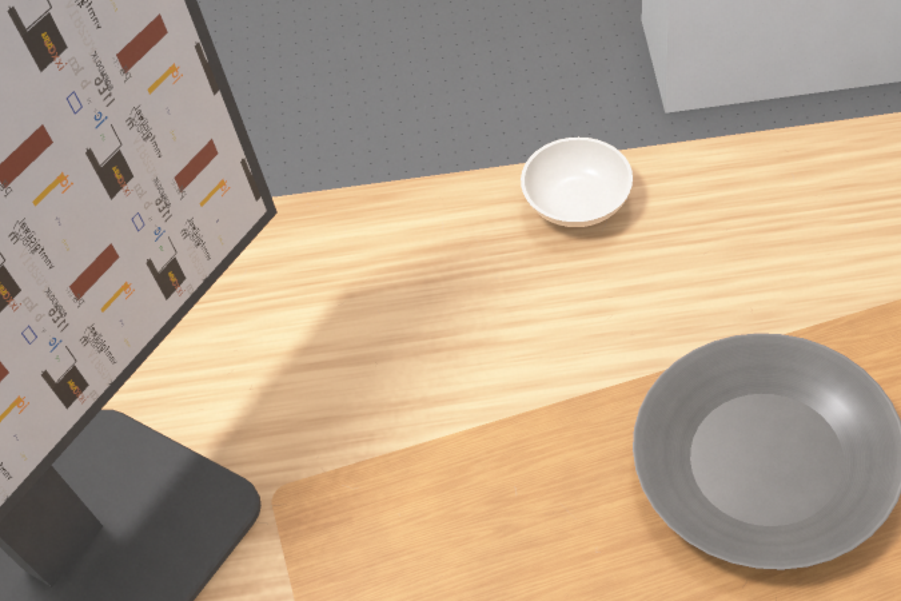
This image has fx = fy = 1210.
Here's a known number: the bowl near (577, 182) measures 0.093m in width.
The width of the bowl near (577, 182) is 0.093m.
